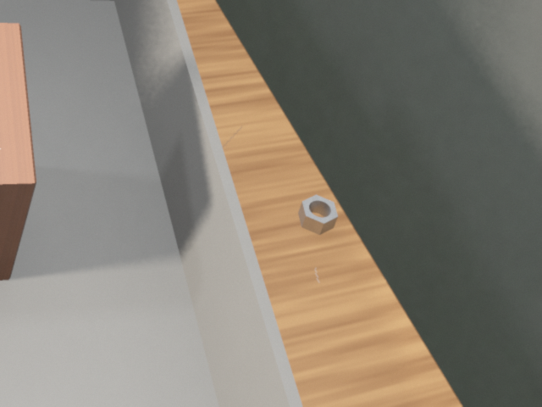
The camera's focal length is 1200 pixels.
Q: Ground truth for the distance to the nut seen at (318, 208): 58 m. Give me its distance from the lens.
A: It looks closer to 57.7 cm, so I'd double-check that 58 m.
